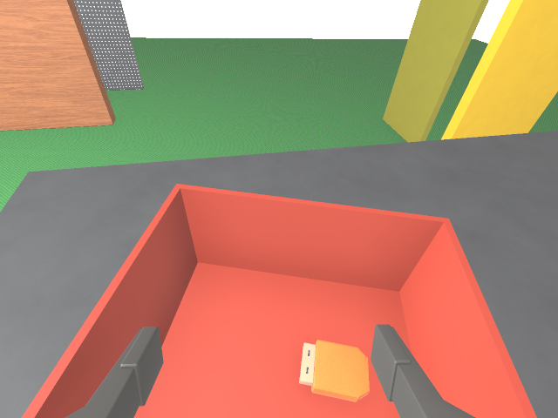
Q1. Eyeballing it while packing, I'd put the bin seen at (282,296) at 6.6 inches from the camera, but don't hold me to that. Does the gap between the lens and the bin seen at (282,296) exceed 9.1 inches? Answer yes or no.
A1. No

